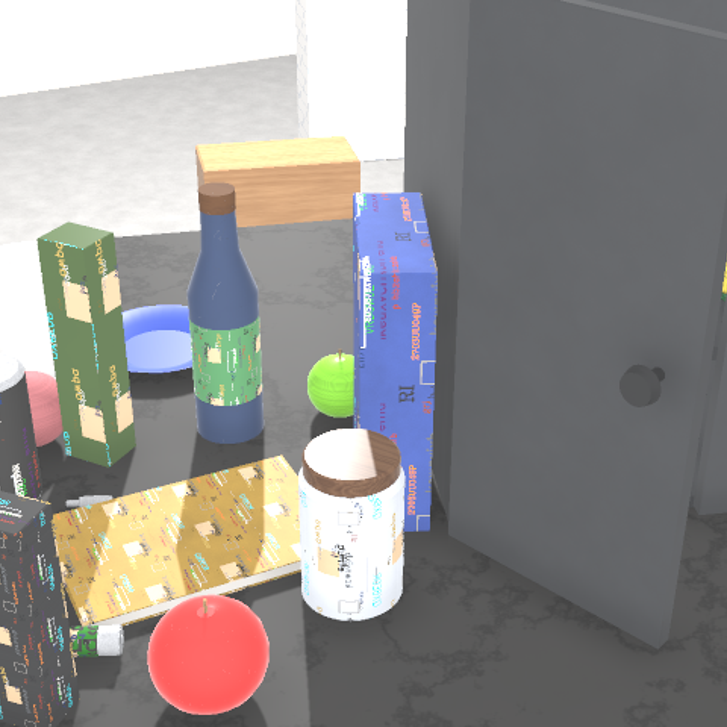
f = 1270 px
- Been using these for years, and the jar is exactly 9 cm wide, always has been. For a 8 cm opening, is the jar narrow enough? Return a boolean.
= False
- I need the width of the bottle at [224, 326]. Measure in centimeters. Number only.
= 7
